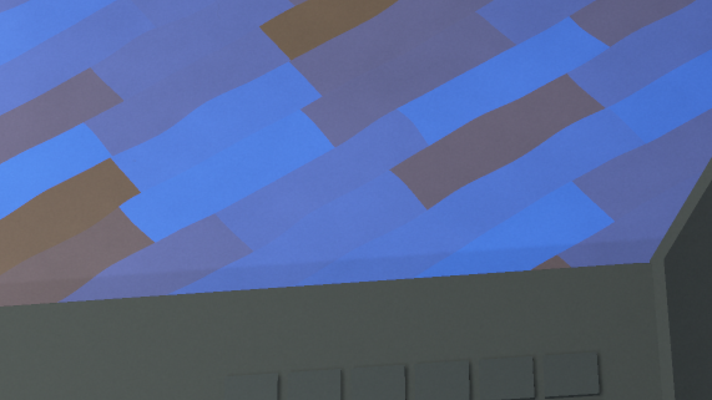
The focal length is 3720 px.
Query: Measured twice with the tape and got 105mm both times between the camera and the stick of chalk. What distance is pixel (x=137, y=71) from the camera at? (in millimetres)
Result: 1224mm.
